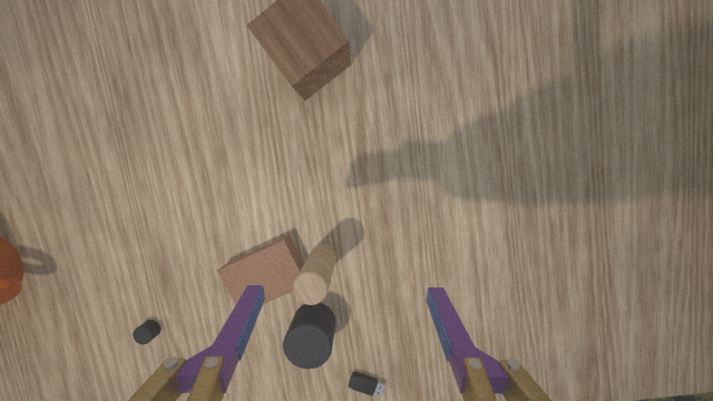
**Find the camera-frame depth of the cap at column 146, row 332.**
291 millimeters

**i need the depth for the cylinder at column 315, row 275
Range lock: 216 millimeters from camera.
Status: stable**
216 millimeters

